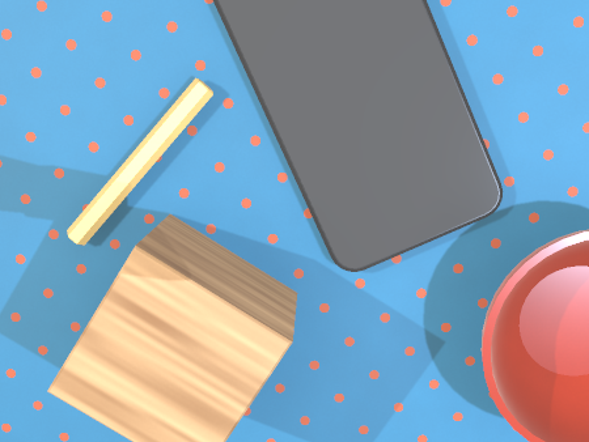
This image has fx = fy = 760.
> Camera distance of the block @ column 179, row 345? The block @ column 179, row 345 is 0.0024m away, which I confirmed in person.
About 0.249m, going by the photo. Is 0.0024m a typo?
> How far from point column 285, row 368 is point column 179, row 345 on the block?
0.075m.
